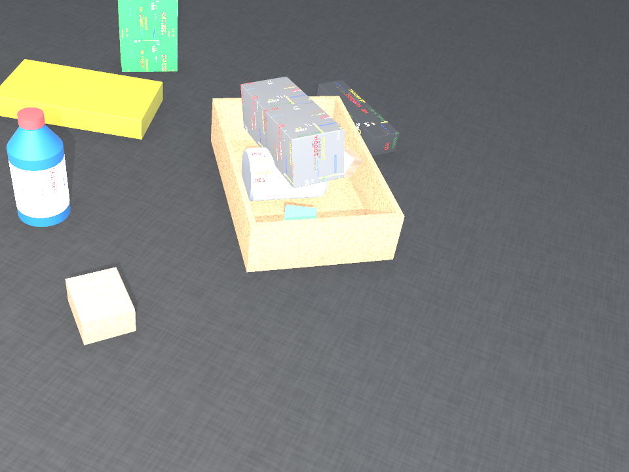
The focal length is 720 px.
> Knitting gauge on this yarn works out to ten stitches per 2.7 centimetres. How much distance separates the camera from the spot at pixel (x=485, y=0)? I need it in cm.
173 cm
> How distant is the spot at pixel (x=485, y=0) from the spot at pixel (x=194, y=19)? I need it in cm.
72.1 cm
